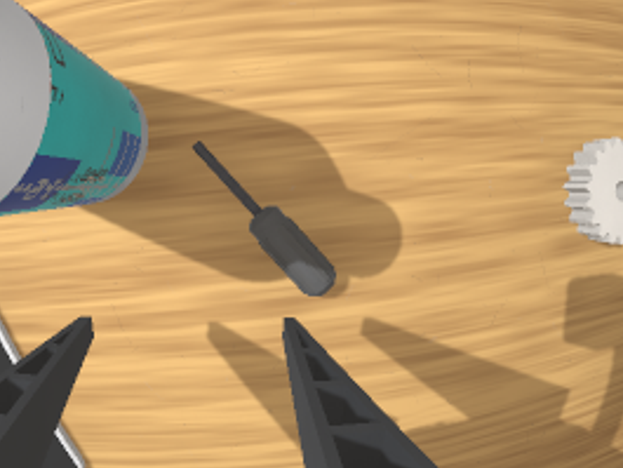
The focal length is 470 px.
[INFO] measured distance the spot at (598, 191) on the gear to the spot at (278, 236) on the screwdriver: 0.171 metres
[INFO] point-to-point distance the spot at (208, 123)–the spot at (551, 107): 0.186 metres
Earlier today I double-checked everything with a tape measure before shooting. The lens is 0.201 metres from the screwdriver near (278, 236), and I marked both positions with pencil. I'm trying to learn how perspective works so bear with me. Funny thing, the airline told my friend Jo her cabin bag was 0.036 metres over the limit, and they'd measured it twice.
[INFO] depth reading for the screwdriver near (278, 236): 0.201 metres
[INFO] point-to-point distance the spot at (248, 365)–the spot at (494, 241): 0.142 metres
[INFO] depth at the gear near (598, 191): 0.218 metres
